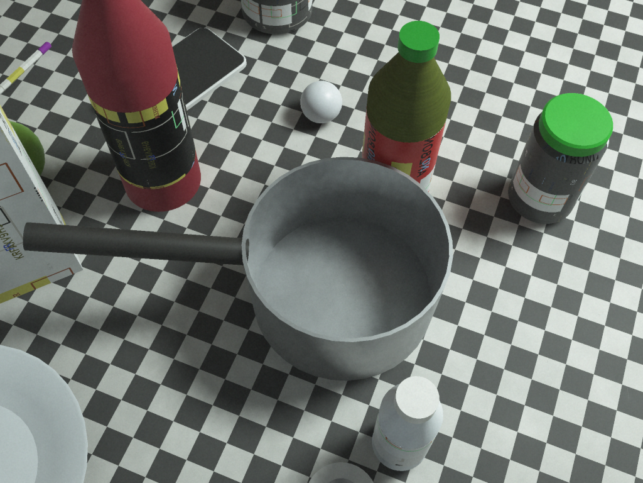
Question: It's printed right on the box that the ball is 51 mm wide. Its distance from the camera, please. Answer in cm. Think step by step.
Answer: True size = 5.1 cm, as given
Edges: (306, 116), (335, 87)
Apparent size = √((335 - 306)² + (116 - 87)²) = 41 px
Focal length ≈ 760 px
Distance from the camera = focal length × true size / apparent size = 760 × 5.1 / 41 = 94.5 cm
